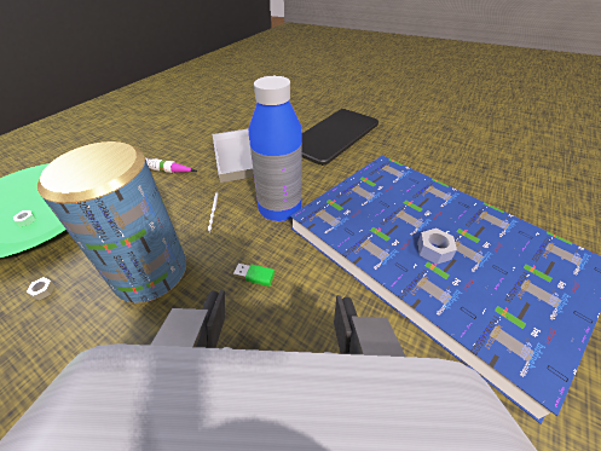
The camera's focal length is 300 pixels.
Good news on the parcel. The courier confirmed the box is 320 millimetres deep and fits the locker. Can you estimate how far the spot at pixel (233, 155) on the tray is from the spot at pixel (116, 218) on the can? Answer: They're about 240 millimetres apart.
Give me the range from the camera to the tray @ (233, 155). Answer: The tray @ (233, 155) sits about 410 millimetres away.
